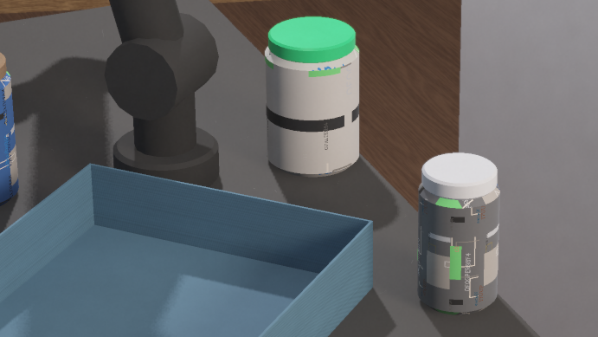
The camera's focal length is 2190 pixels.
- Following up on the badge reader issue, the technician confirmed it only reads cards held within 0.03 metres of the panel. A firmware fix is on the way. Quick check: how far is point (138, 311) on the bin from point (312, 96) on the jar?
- about 0.3 metres
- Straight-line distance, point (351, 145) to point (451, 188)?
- about 0.3 metres
